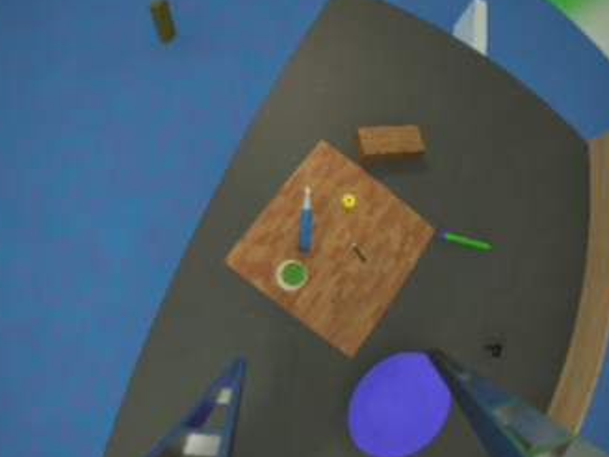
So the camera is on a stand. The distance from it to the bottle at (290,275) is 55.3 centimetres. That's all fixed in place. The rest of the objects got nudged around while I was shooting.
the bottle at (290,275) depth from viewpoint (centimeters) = 55.3
